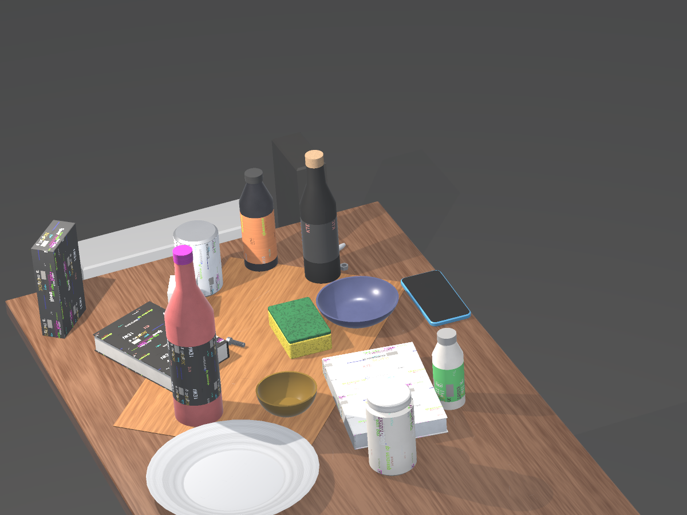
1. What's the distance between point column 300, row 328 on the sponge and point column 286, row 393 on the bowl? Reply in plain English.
Point column 300, row 328 on the sponge and point column 286, row 393 on the bowl are 0.14 m apart.
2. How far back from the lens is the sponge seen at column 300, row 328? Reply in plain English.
Relative to the camera, the sponge seen at column 300, row 328 sits at a depth of 4.9 m.
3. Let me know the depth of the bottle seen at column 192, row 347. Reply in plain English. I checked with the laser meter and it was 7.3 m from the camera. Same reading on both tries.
The camera sees the bottle seen at column 192, row 347 at a depth of 7.3 m.
